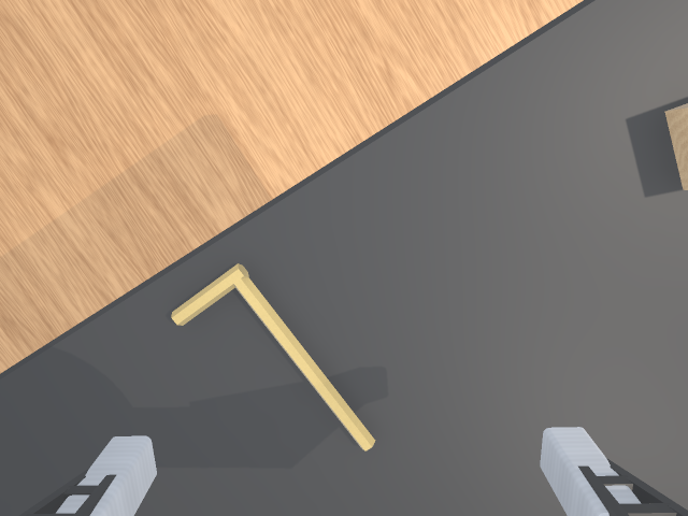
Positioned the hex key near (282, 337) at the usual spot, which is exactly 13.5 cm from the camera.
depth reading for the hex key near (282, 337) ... 13.5 cm
